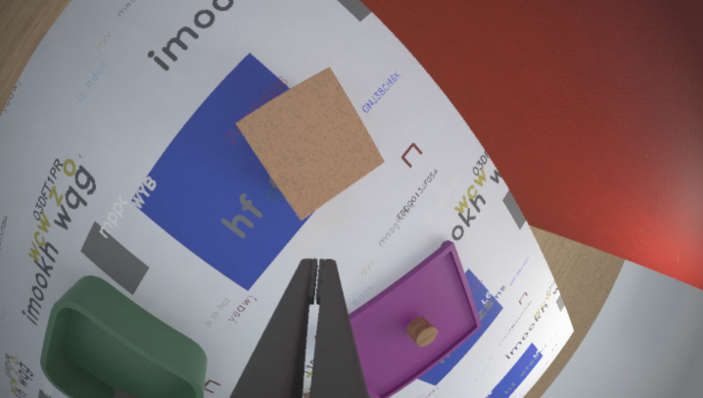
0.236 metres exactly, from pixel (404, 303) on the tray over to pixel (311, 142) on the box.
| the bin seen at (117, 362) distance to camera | 0.21 metres |
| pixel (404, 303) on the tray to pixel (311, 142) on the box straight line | 0.236 metres |
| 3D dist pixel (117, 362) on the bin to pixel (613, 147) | 0.881 metres |
